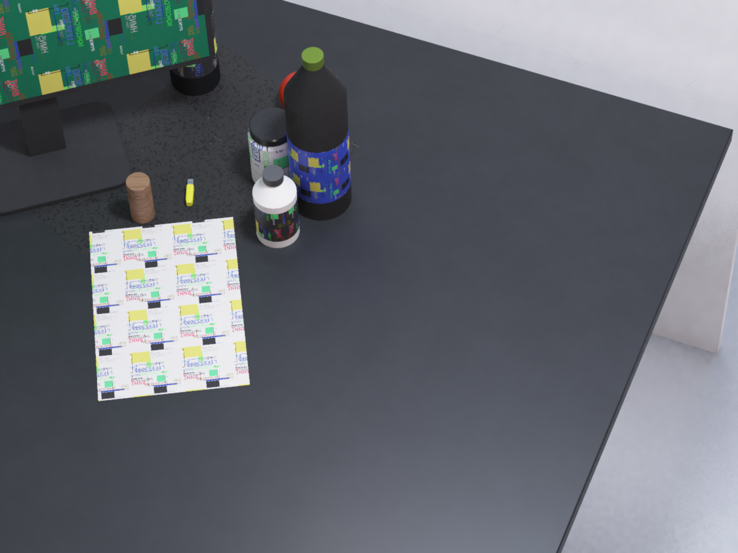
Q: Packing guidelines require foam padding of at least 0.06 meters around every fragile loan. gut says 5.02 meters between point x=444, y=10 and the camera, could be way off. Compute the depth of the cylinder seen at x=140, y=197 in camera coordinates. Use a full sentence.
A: The distance between the lens and the cylinder seen at x=140, y=197 is 3.39 meters.
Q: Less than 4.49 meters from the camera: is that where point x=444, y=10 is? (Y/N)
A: Y
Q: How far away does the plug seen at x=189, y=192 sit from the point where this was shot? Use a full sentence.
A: The plug seen at x=189, y=192 has a depth from the camera of 3.46 meters.
